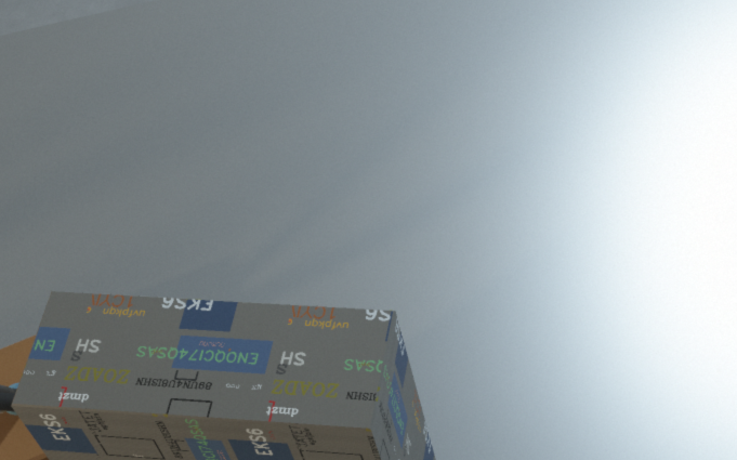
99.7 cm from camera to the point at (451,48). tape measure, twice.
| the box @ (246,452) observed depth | 63.7 cm. |
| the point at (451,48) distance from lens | 99.7 cm. |
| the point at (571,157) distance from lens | 92.8 cm. |
